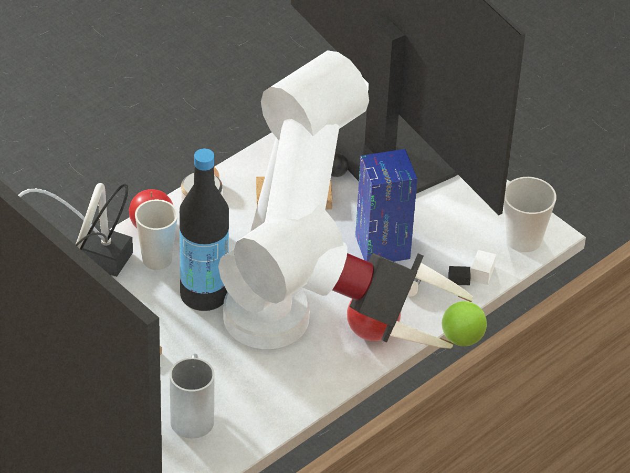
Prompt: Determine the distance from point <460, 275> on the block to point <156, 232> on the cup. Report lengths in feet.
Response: 1.6 feet

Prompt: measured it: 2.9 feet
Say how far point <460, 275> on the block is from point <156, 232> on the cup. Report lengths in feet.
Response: 2.9 feet

